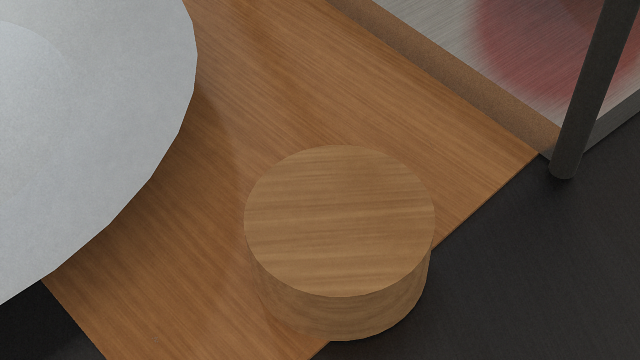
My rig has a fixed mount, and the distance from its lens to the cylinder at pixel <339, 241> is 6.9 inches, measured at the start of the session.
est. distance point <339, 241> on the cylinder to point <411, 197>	0.9 inches.
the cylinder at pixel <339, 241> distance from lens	6.9 inches.
